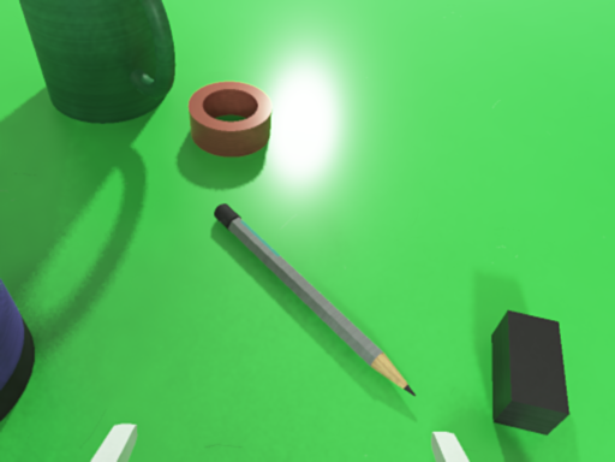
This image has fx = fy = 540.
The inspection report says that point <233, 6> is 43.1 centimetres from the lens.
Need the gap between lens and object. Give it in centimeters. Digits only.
43.1
